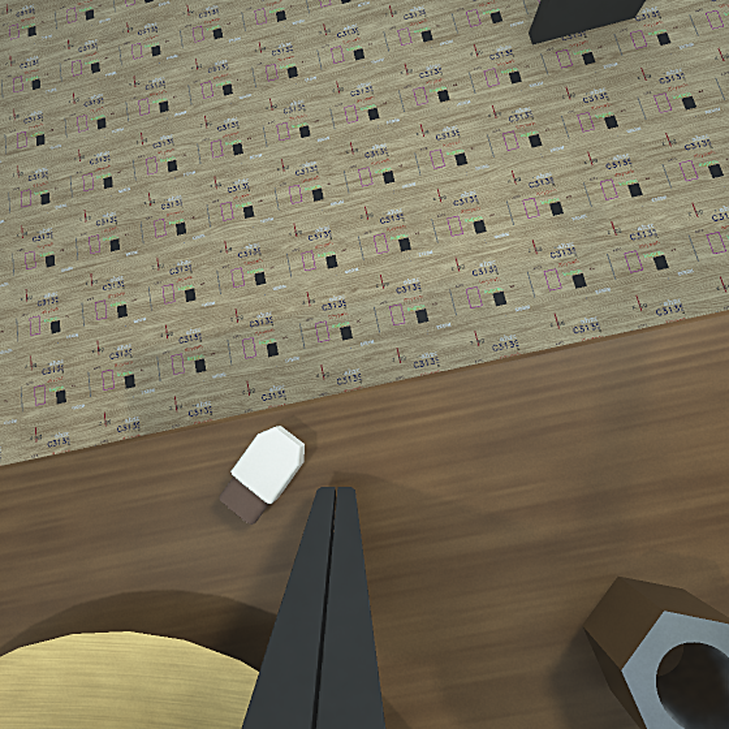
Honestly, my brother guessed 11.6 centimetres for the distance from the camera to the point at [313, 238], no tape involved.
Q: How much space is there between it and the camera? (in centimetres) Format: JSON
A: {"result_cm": 86.6}
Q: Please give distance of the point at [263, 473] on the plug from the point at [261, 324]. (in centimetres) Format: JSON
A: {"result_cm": 77.6}
